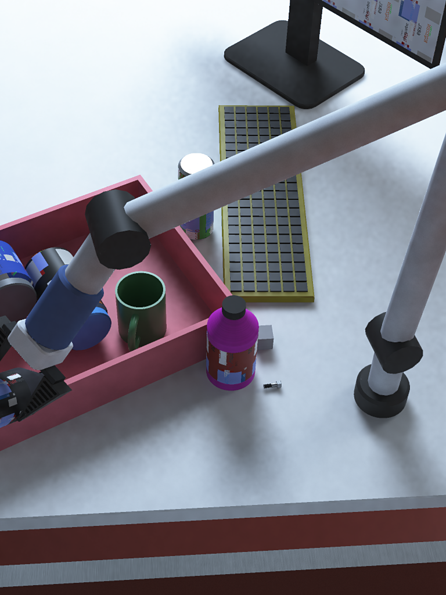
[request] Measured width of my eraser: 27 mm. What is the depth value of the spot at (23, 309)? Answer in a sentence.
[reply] The spot at (23, 309) is at a depth of 1345 mm.
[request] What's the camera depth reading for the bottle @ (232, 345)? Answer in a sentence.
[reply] In camera coordinates, the bottle @ (232, 345) has a depth of 1248 mm.
